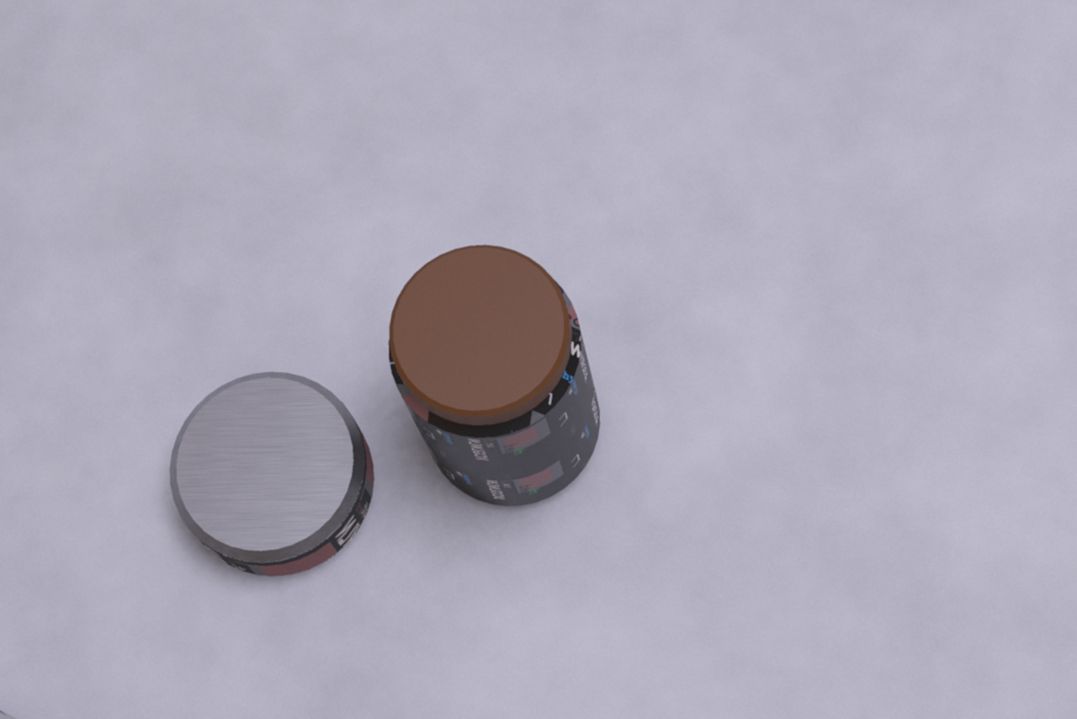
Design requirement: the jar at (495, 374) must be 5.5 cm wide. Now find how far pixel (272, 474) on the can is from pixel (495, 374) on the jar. About 14.5 cm
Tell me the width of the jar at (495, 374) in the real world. About 7.4 cm
